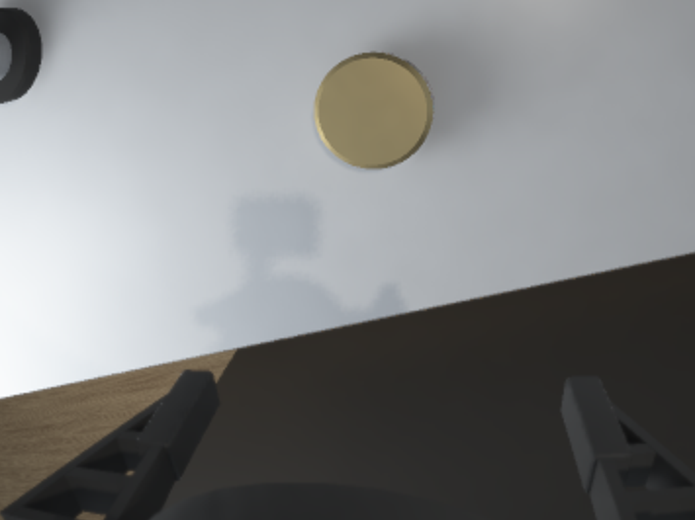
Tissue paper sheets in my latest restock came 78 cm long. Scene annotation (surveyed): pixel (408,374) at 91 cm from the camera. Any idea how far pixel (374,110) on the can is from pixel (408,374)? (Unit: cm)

Roughly 64.1 cm

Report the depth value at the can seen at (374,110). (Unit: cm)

Roughly 34.1 cm

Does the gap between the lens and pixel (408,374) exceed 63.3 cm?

Yes

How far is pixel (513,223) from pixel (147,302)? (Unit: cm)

Roughly 30.6 cm

